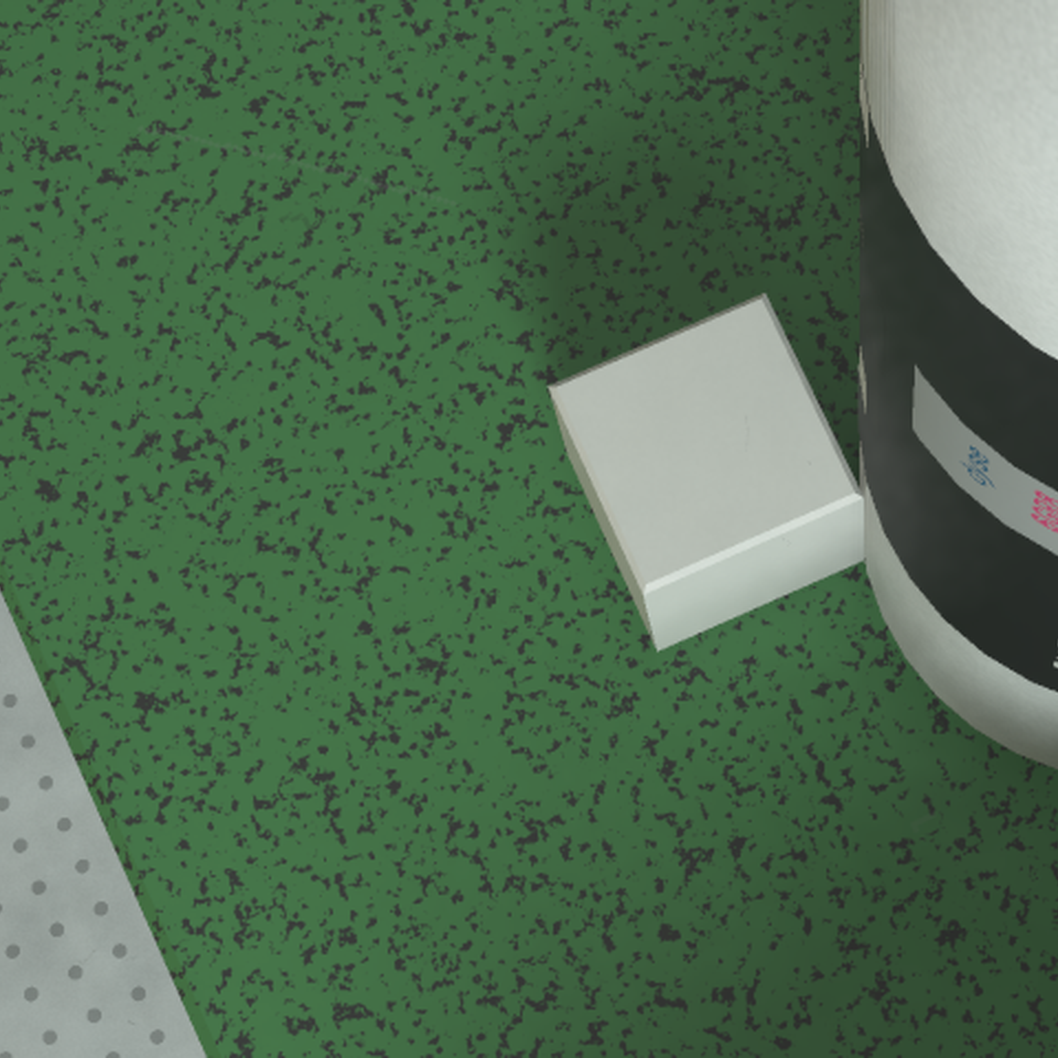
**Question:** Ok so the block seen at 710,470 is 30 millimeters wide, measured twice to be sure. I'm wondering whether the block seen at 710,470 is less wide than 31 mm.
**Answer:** Yes.

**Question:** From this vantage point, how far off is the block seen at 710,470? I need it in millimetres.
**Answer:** 383

